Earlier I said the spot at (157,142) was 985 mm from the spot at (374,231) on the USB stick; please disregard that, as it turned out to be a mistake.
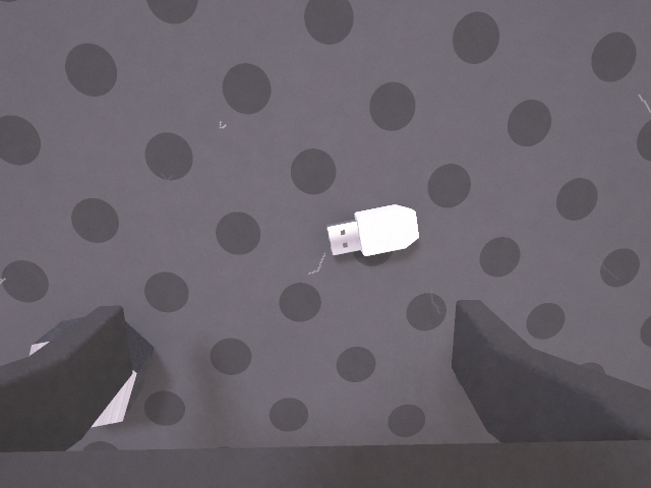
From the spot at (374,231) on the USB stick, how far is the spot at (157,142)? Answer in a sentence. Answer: A straight line from the spot at (374,231) on the USB stick to the spot at (157,142) would be 89 mm long.
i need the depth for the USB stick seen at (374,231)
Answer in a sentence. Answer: Relative to the camera, the USB stick seen at (374,231) sits at a depth of 162 mm.
